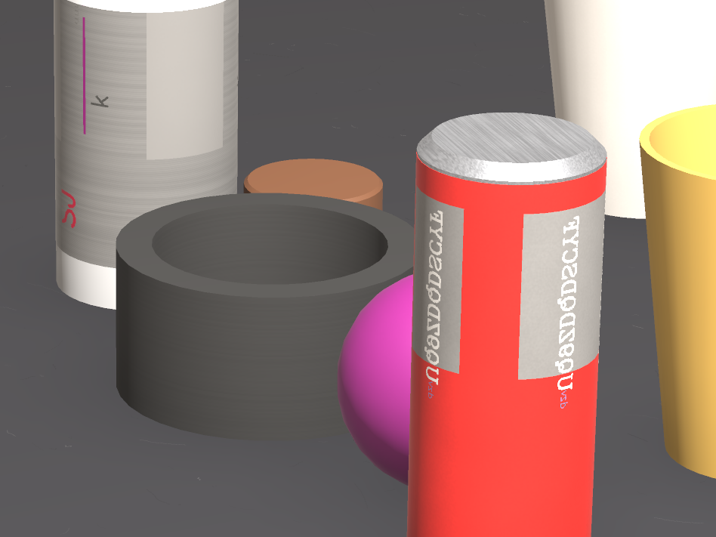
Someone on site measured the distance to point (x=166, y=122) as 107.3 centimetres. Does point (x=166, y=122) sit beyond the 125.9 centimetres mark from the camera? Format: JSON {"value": false}
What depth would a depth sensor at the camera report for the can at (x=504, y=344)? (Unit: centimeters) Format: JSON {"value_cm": 88.6}
